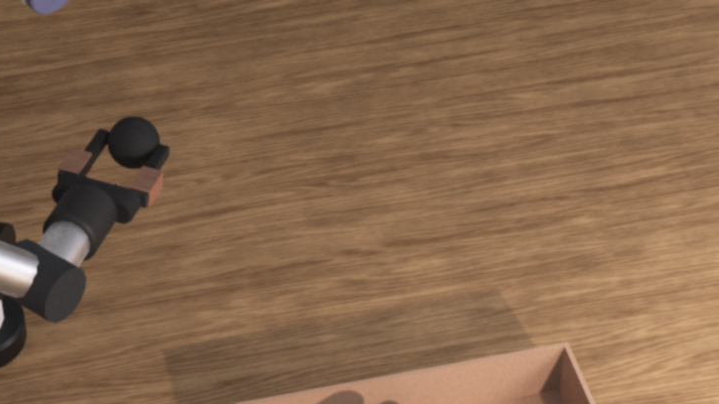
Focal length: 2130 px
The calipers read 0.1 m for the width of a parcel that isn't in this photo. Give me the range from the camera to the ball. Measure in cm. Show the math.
Actual size ~ 5.0 cm
Edge pixels: (112, 128), (151, 154)
Size in the image = sqrt((151 - 112)**2 + (154 - 128)**2) = 47 px
Depth = focal length * actual size / size in the image = 2130 * 5.0 / 47 = 226.6 cm
